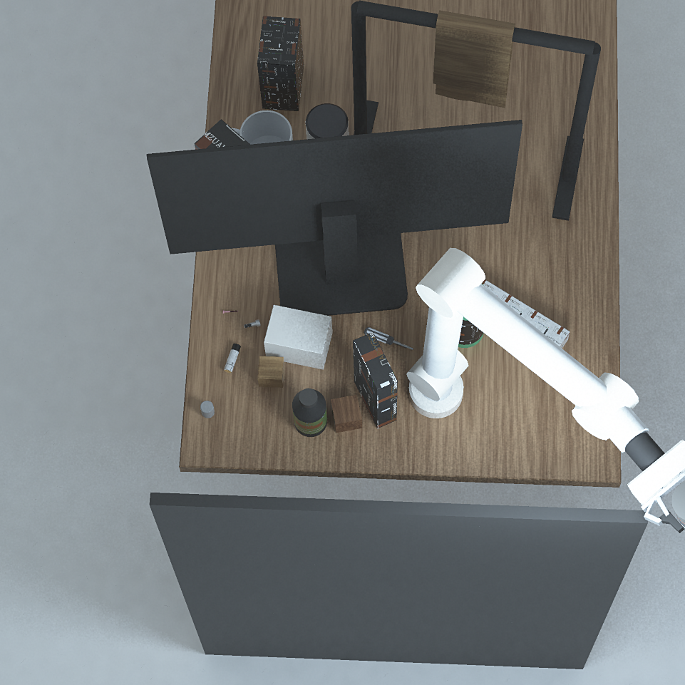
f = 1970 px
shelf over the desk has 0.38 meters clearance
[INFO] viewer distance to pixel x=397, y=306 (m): 3.37
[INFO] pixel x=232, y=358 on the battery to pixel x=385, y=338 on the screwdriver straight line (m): 0.26
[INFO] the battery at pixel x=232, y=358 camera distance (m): 3.34
